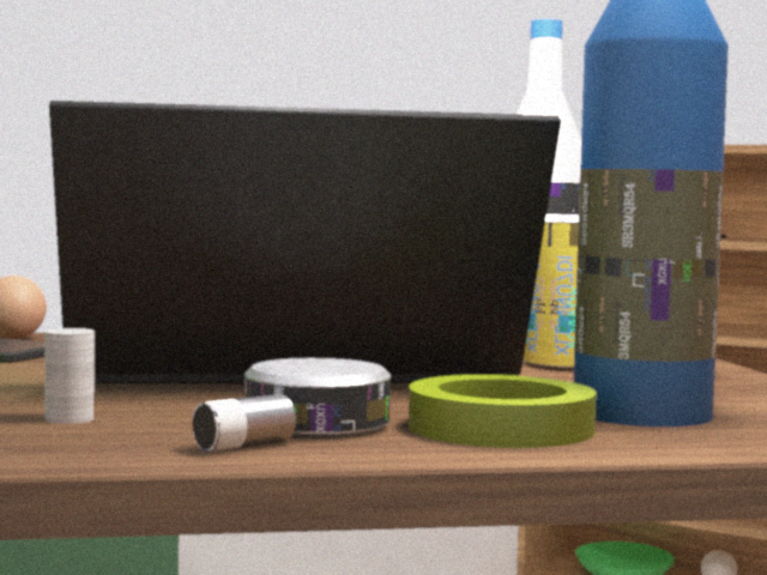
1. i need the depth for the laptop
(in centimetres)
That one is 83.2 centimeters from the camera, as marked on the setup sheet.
83.2
